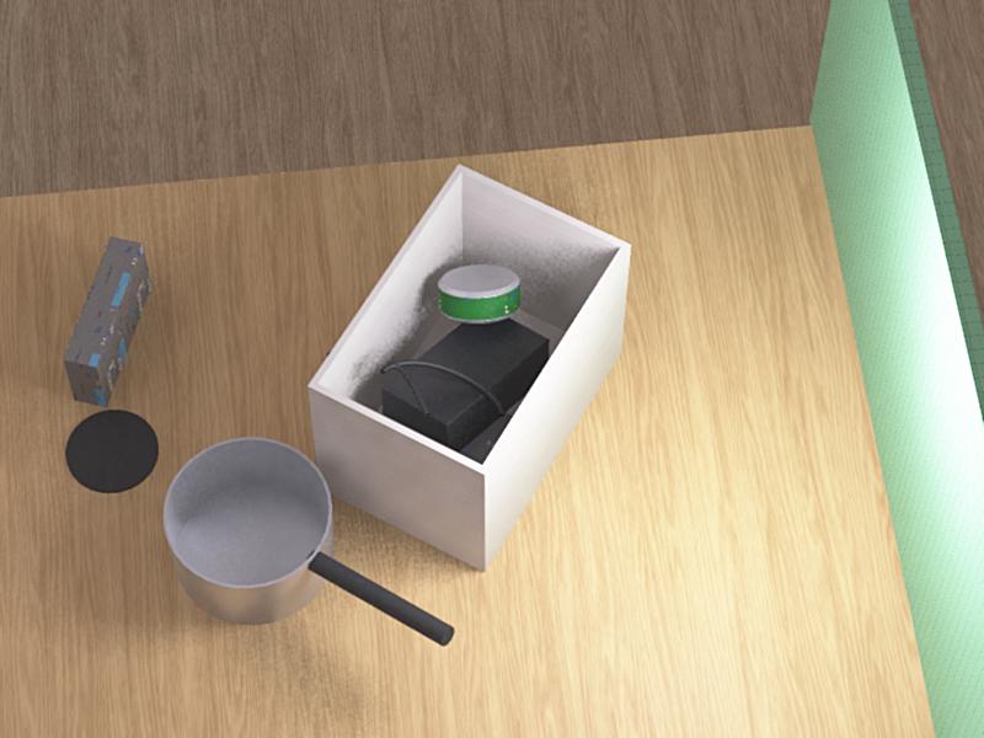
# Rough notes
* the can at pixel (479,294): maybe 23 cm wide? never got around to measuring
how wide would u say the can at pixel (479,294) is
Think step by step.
Depth ≈ 281.6 cm
Endpoints: (439, 293), (519, 293)
Apparent span = 519 - 439 = 80 px
Focal length ≈ 2730 px
Real span = depth * apparent span / focal length = 281.6 * 80 / 2730 = 8.3 cm
